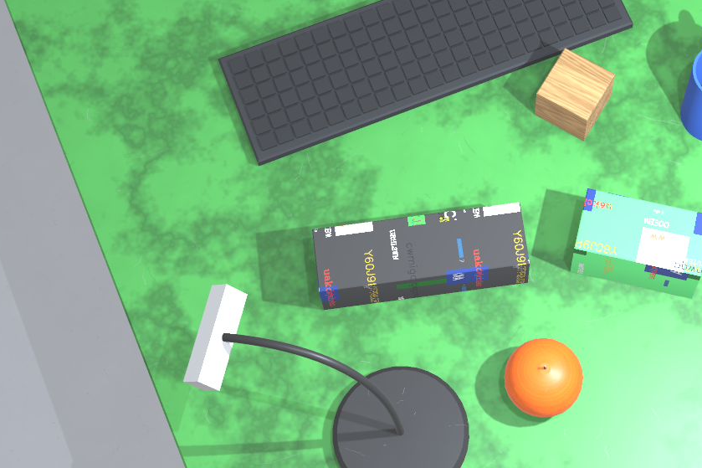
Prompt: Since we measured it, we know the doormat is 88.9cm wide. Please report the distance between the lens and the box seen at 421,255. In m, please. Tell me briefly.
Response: About 1.74 metres.

